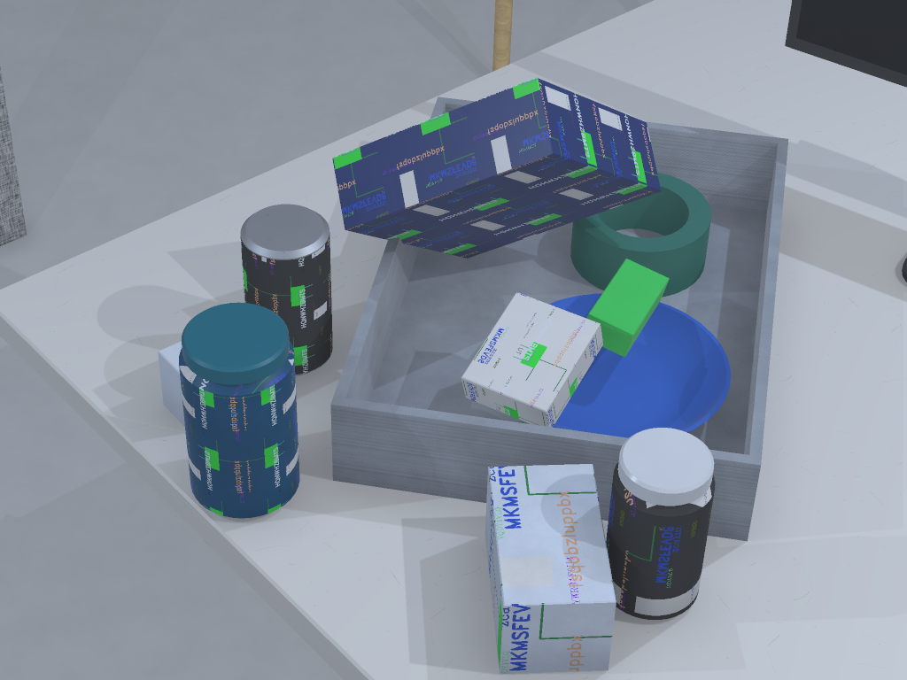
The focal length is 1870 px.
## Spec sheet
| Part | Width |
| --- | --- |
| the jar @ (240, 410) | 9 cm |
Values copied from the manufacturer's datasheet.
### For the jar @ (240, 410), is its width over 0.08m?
Yes

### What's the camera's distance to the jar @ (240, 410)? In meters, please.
1.48

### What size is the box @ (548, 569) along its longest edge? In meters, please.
0.17

